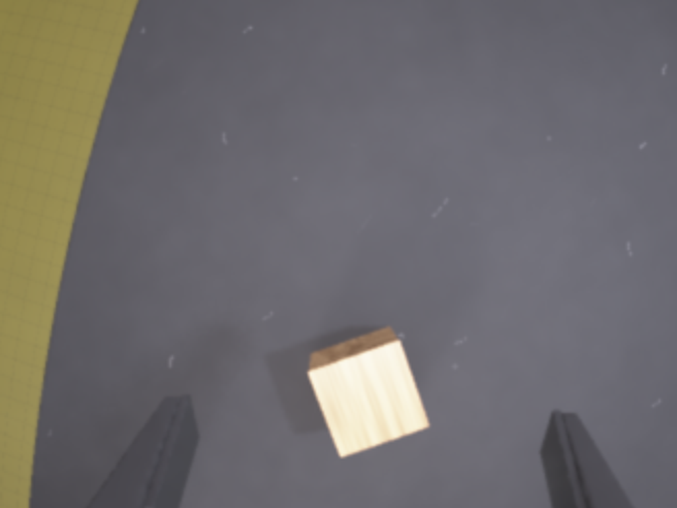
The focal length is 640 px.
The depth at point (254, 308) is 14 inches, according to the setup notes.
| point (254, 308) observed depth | 14 inches |
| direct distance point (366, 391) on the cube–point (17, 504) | 60 inches |
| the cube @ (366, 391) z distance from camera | 12.2 inches |
